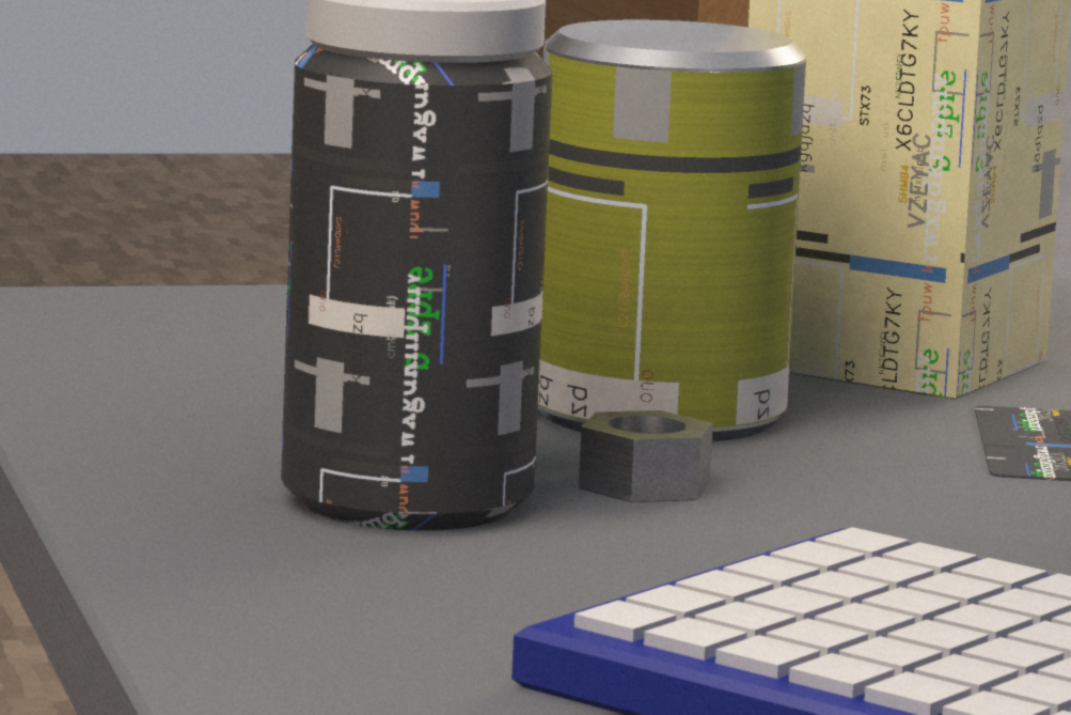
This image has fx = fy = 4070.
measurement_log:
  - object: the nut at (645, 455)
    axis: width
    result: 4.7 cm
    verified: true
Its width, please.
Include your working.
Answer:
Real size = 4.7 cm (your figure)
No estimate is needed, so the answer is 4.7 cm.
